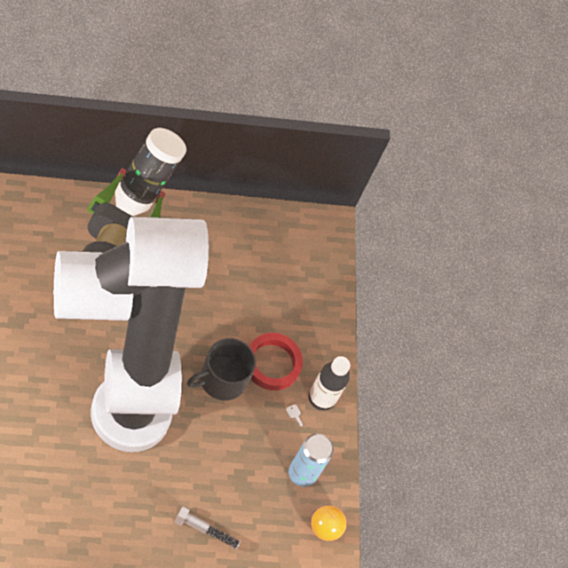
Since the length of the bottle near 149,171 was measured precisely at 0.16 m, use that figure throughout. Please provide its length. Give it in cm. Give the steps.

True size ≈ 16.0 cm (given)
Answer: 16.0 cm
